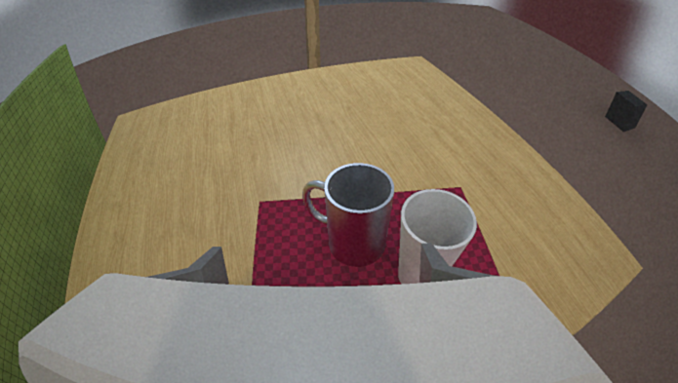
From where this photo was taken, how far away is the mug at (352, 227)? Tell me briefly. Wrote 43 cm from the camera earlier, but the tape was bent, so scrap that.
Seen from the camera, the mug at (352, 227) lies at a depth of 32.9 cm.
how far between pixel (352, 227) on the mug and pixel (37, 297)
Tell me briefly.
A straight line from pixel (352, 227) on the mug to pixel (37, 297) would be 51.6 cm long.
